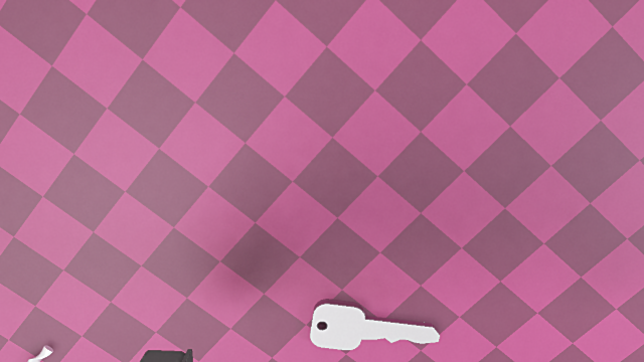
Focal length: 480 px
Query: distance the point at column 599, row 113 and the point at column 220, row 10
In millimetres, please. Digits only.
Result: 118
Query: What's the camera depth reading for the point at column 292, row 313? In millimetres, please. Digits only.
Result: 172
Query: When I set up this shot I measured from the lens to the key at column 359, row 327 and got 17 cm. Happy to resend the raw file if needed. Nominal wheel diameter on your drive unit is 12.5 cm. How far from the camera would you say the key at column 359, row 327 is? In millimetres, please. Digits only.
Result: 170
